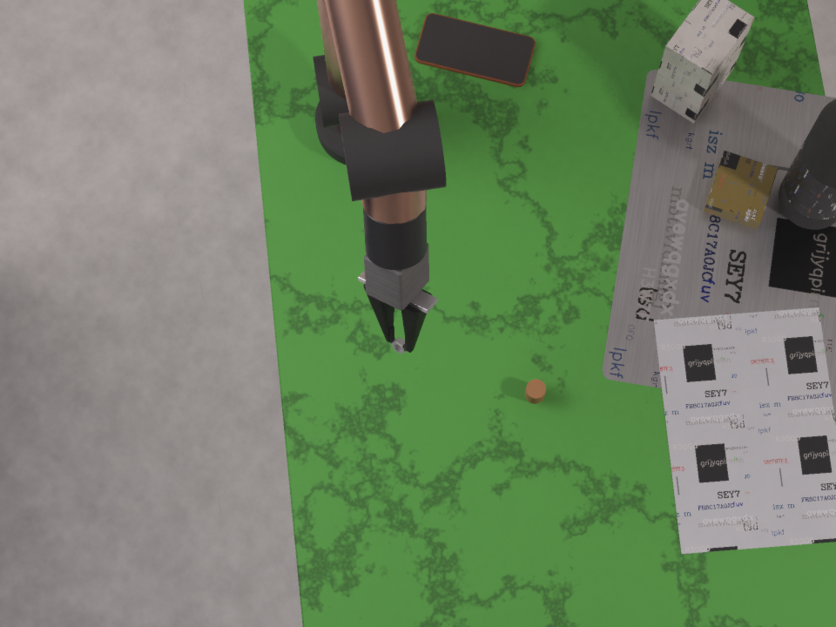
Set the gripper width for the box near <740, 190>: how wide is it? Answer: Around 7 centimetres across.
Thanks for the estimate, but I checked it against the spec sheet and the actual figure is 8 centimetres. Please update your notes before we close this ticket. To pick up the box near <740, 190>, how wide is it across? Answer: 8 centimetres wide.
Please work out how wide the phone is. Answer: 8 centimetres
